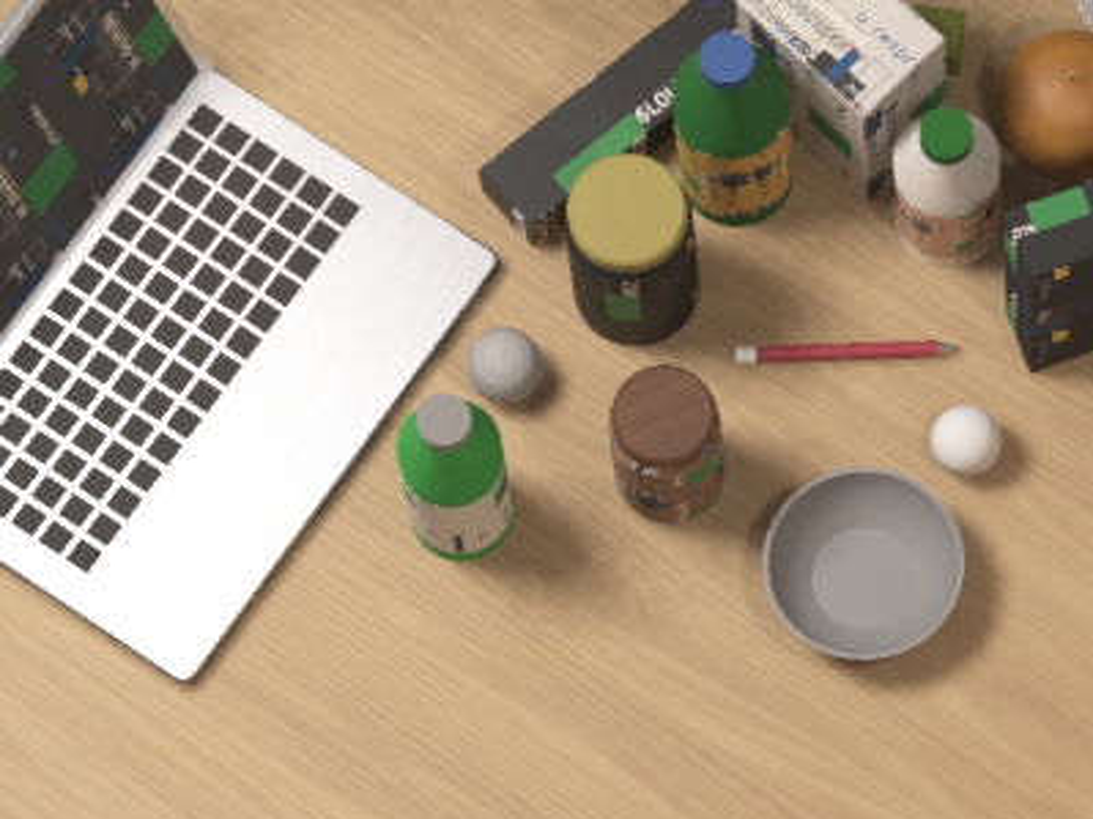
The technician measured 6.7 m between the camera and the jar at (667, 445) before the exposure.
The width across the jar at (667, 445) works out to 0.08 m.
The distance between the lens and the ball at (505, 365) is 6.82 m.
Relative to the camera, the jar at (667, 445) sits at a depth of 6.7 m.
